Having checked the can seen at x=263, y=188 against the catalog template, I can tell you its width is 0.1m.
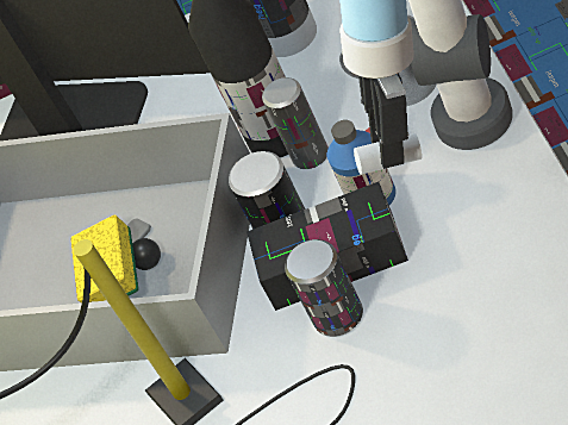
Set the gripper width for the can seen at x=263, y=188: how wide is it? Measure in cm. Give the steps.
Real span ≈ 10.0 cm (given)
So the width is 10.0 cm.
